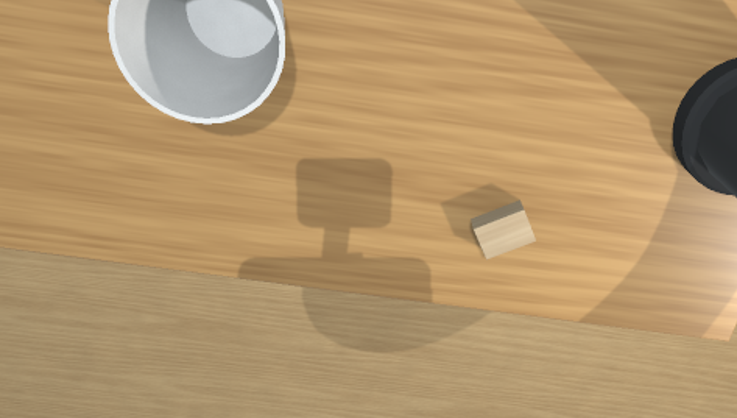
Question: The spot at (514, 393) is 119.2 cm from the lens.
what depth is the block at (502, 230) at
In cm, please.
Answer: It's 36.7 cm away.

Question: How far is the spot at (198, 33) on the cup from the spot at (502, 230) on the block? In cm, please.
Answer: 18.3 cm

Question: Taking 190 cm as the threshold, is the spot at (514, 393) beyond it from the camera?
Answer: No.

